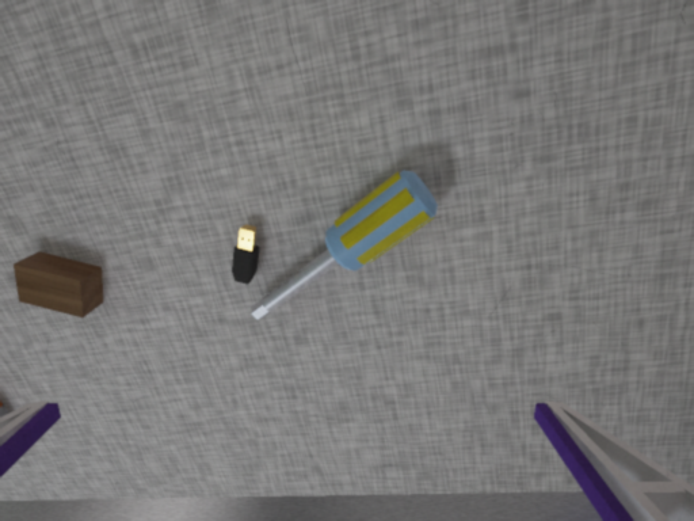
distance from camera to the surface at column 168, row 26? about 20.1 cm
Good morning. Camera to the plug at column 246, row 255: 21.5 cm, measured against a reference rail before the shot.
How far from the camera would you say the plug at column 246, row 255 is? 21.5 cm
